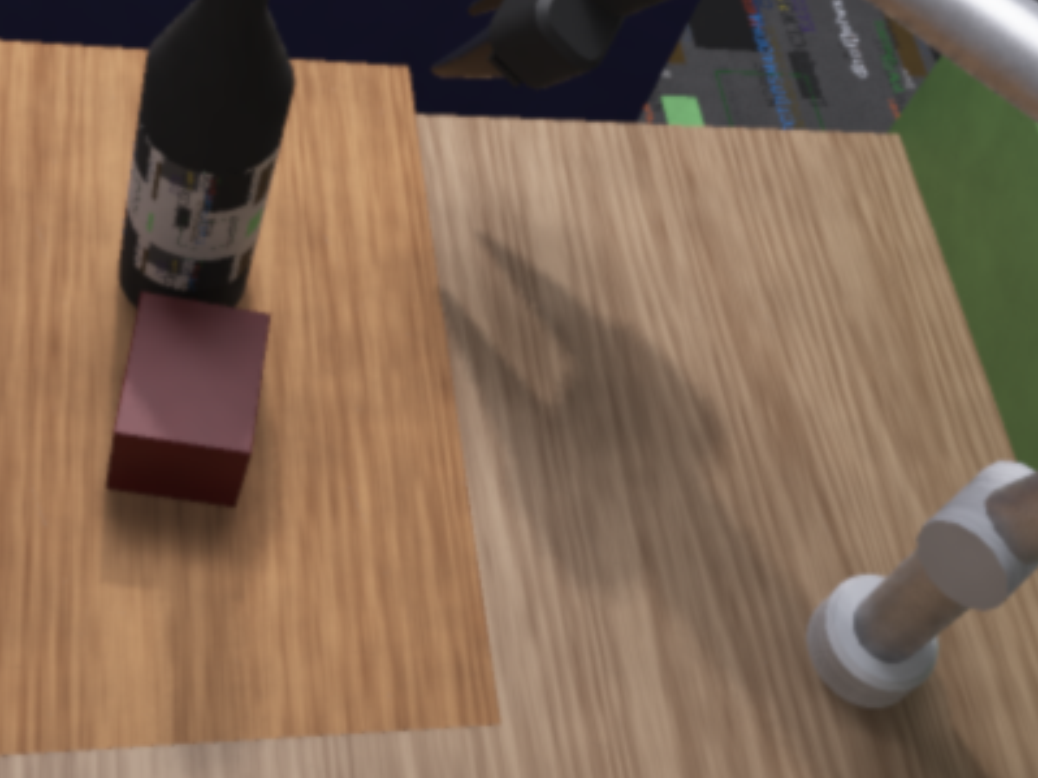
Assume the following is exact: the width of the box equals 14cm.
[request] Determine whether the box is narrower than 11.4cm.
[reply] No.
